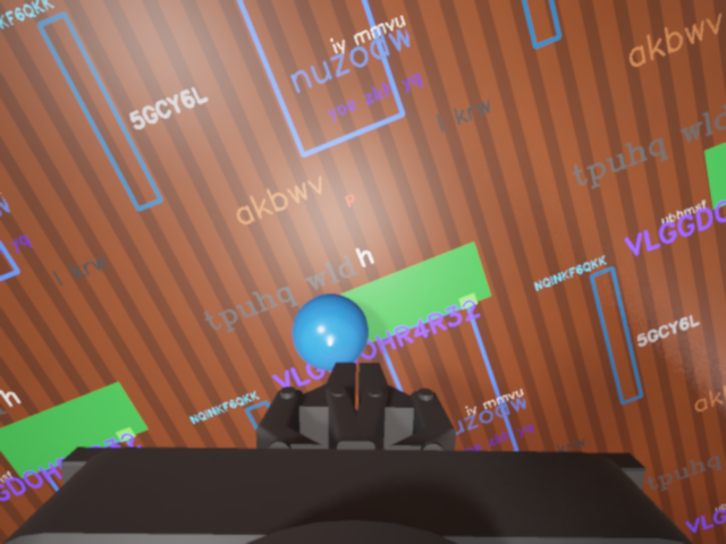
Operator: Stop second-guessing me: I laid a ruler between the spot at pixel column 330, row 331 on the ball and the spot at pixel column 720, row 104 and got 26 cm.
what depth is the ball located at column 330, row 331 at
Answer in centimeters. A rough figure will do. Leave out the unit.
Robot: 19
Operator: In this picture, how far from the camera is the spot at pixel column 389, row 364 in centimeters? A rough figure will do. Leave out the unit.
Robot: 24
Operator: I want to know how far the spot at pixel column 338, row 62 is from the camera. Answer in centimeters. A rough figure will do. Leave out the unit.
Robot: 20
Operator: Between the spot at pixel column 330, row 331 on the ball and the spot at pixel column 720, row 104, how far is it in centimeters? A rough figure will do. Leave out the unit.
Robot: 26
